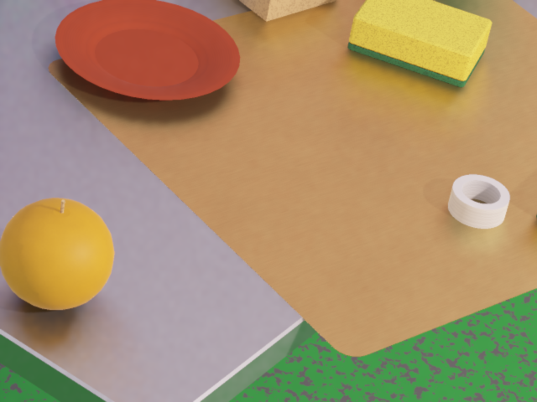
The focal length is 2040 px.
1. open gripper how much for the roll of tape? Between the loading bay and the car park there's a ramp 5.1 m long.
0.05 m.
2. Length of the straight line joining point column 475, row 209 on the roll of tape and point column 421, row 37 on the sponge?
0.23 m.
